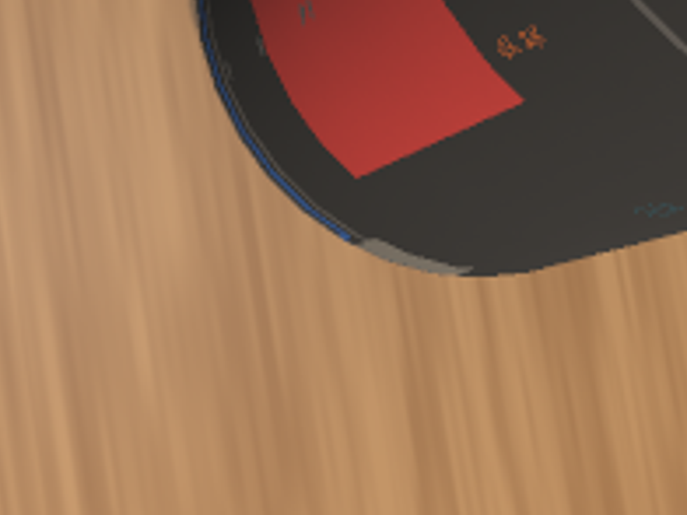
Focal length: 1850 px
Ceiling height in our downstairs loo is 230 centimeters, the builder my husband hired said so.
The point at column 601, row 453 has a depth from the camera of 22.7 centimeters.
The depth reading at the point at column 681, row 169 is 15.8 centimeters.
